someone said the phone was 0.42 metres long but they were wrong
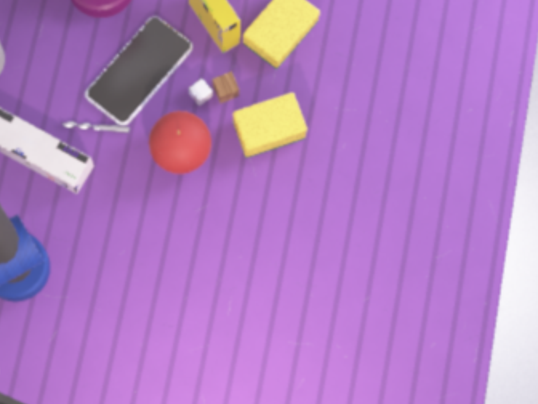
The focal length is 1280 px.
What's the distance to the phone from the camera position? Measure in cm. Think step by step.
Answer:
Actual size ≈ 15.0 cm
Edge pixels: (103, 111), (174, 30)
Apparent size = sqrt((174 - 103)^2 + (111 - 30)^2) = 108 px
Depth = focal length * actual size / apparent size = 1280 * 15.0 / 108 = 177.8 cm
